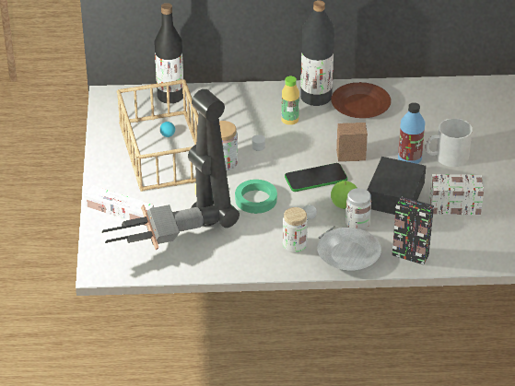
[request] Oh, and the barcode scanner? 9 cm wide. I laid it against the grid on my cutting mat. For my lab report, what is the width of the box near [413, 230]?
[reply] Roughly 9 cm
